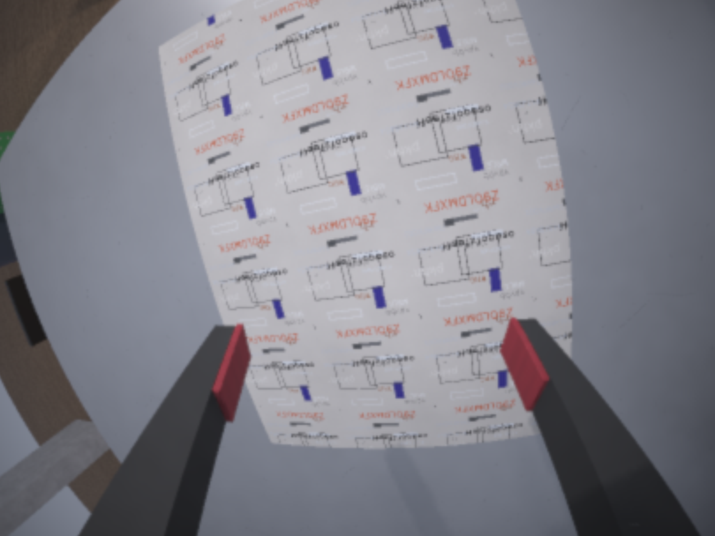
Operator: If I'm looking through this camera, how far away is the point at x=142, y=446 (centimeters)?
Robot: 6.7
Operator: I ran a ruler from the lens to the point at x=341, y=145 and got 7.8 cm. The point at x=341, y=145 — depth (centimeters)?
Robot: 7.8
